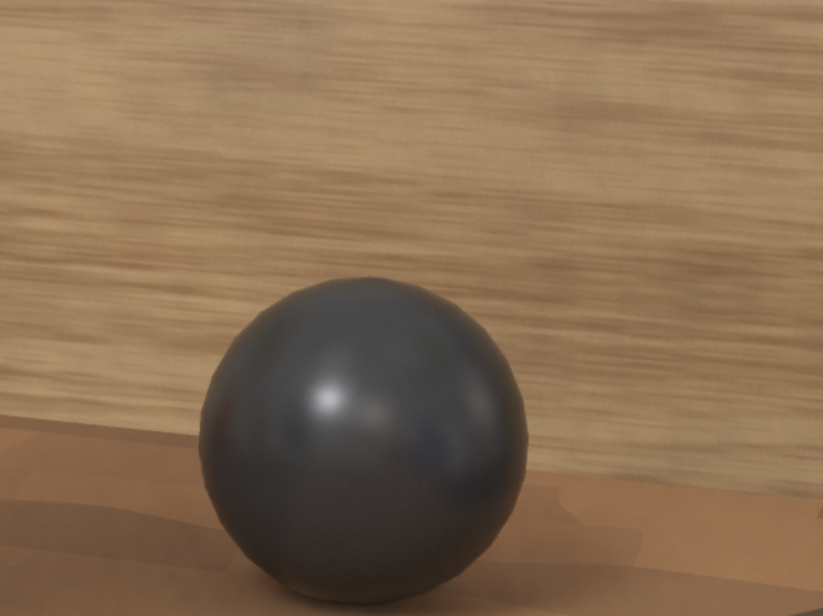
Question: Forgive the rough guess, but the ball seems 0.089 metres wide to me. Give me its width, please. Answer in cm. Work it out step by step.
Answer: Depth ≈ 43.3 cm
Edge pixels: (199, 441), (528, 441)
Size in pixels = 528 - 199 = 329 px
Focal length ≈ 2190 px
Physical size = depth * size in pixels / focal length = 43.3 * 329 / 2190 = 6.5 cm
